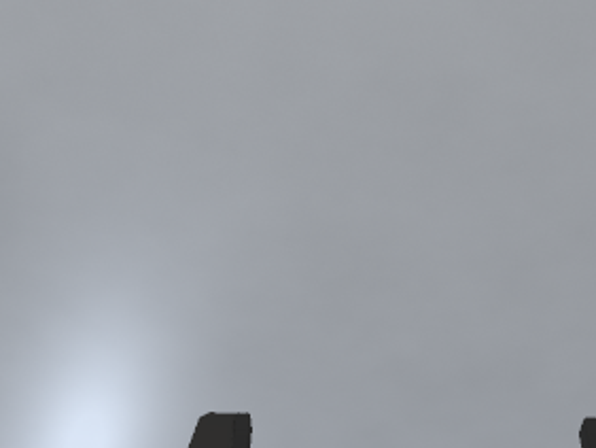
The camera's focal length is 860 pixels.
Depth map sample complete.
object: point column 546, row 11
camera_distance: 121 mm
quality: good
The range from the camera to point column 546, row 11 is 121 mm.
